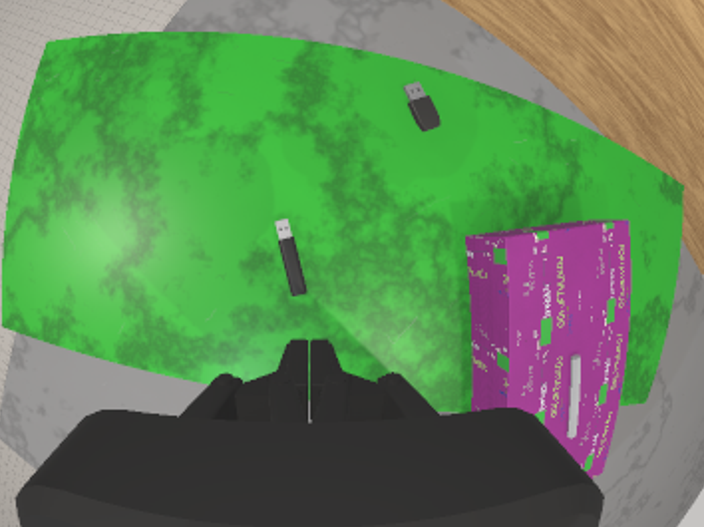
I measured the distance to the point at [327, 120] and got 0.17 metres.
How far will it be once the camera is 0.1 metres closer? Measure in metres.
0.07 metres
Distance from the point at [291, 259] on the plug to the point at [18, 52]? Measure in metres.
1.363 metres
